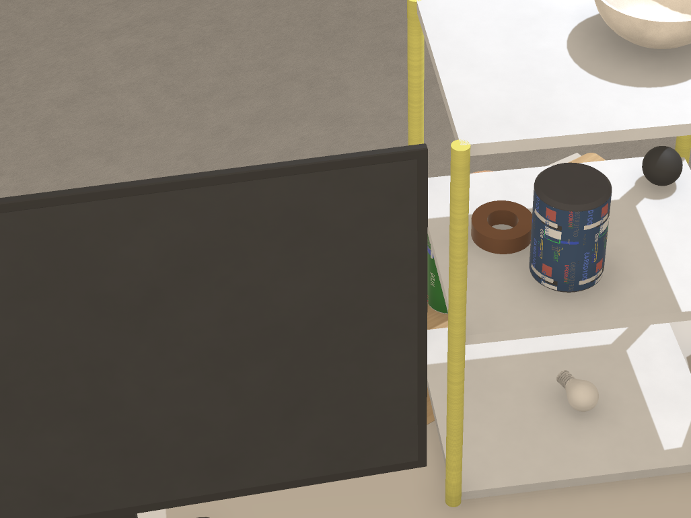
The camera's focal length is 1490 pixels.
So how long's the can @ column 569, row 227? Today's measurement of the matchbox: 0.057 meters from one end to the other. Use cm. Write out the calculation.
Distance from the camera ≈ 144.4 cm
Opposite edges: (562, 291), (575, 163)
Size in the image = √((575 - 562)² + (291 - 163)²) = 129 px
Physical size = distance from the camera × size in the image / focal length = 144.4 × 129 / 1490 = 12.5 cm
